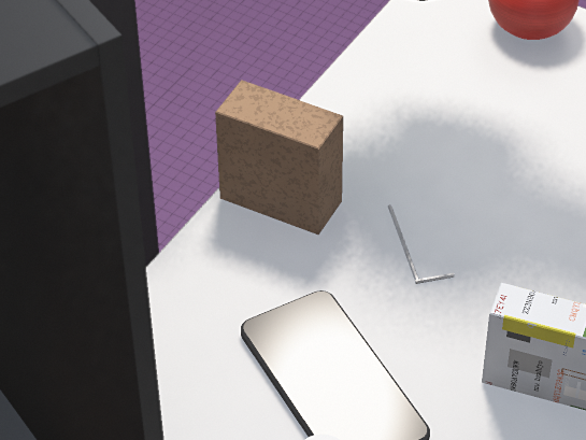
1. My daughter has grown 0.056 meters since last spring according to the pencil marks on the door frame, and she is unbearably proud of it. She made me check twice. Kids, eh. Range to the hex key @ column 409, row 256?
about 1.223 meters
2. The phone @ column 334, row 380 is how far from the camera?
about 1.141 meters
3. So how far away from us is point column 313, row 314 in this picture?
about 1.18 meters
